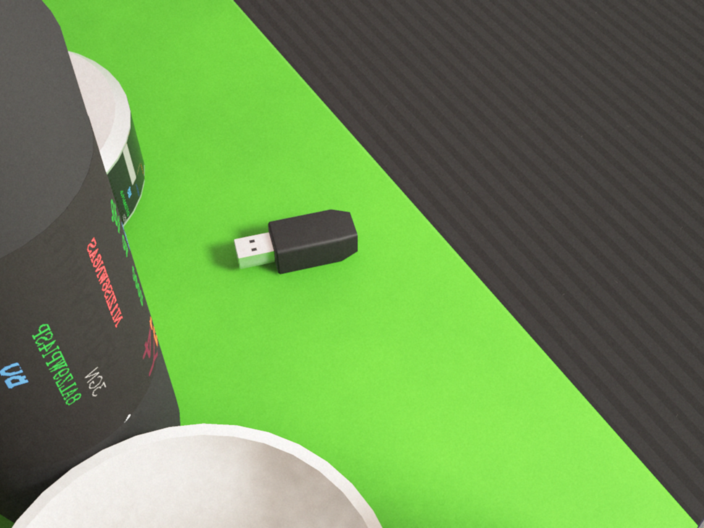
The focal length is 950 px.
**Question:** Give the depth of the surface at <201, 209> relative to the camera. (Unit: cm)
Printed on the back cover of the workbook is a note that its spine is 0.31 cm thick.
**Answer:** The z-distance from the camera to the surface at <201, 209> is 33.3 cm.

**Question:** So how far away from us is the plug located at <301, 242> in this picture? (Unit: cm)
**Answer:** The distance between the lens and the plug located at <301, 242> is 30.8 cm.

